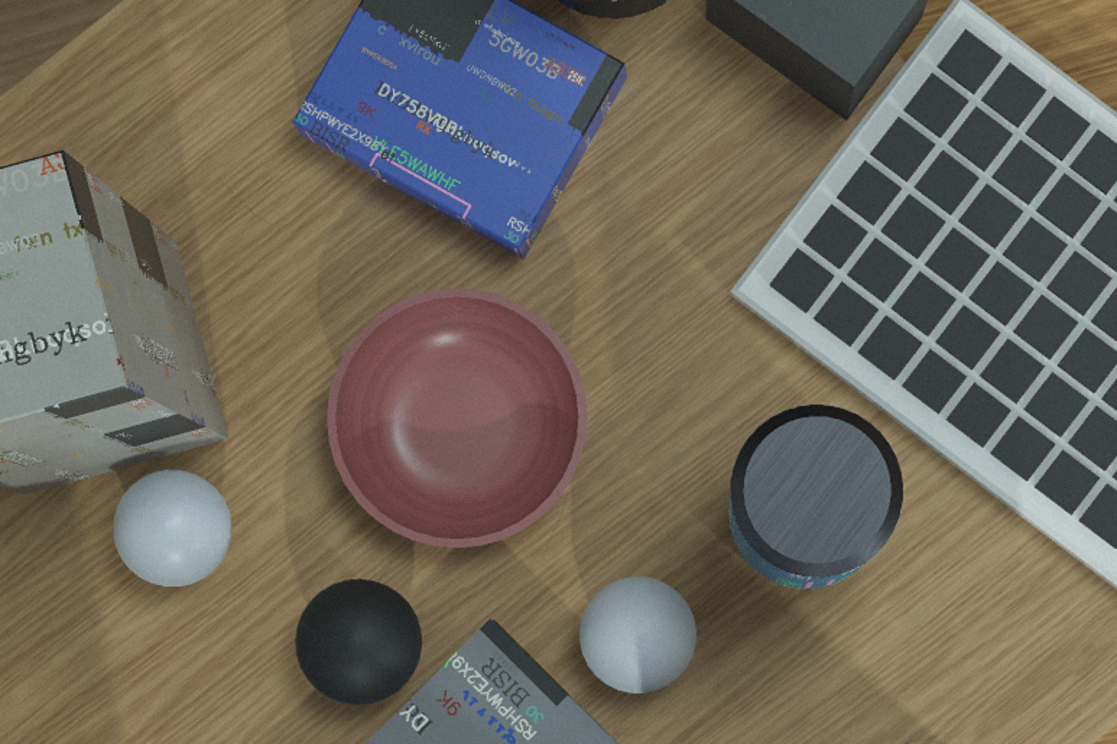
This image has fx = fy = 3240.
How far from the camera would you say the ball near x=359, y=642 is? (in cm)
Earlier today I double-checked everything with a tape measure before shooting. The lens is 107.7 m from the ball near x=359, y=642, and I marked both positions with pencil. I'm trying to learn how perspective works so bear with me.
107.7 m can't be right. It looks like about 107.7 centimetres.
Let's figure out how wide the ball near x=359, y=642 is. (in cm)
Approximately 4.2 centimetres.
